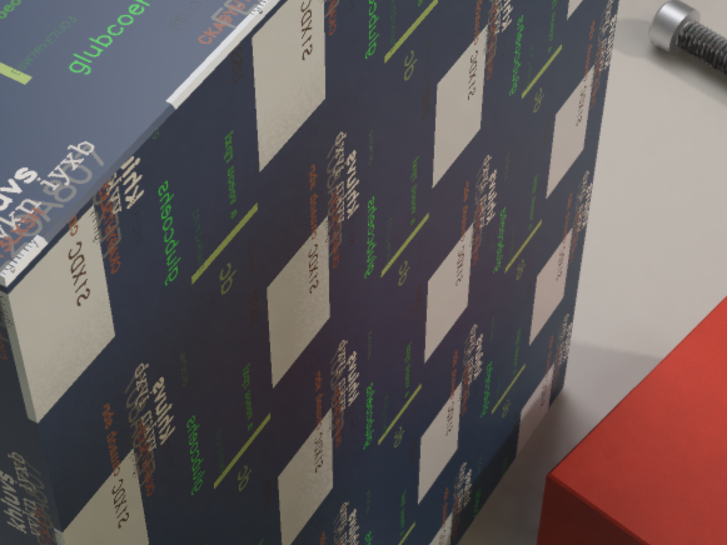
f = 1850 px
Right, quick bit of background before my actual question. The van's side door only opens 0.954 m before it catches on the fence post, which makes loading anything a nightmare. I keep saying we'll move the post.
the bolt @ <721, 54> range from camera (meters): 0.669
